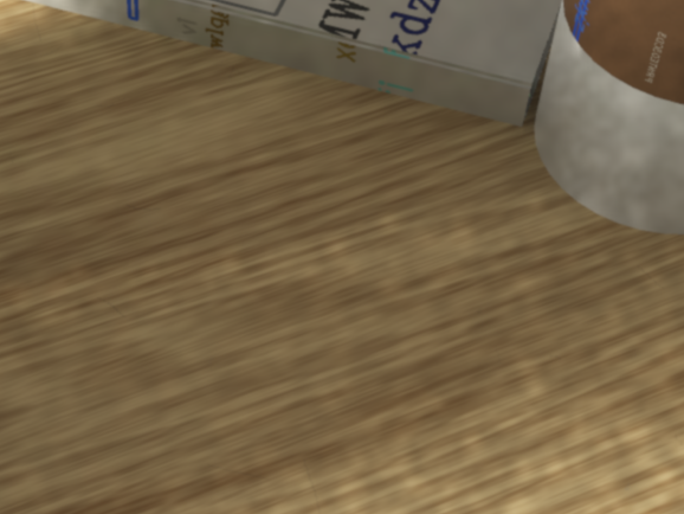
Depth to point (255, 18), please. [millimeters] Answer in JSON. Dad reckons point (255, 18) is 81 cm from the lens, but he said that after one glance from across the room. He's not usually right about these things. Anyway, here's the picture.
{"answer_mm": 397}

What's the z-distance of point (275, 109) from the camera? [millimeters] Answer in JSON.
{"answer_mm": 395}

